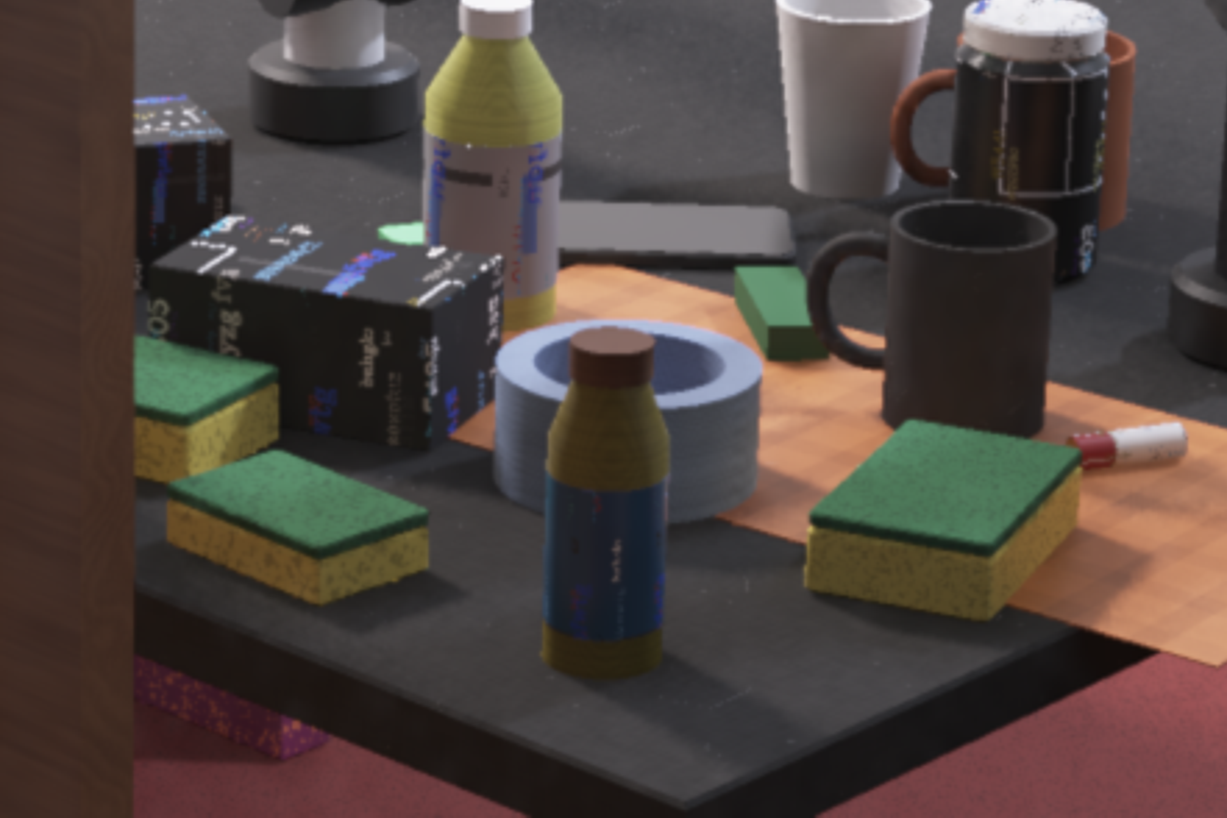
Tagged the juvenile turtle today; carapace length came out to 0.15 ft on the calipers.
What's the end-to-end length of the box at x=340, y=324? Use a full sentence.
The longest visible dimension of the box at x=340, y=324 is 0.5 ft.

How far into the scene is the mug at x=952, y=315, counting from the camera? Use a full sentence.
The camera is separated from the mug at x=952, y=315 by 6.2 ft.

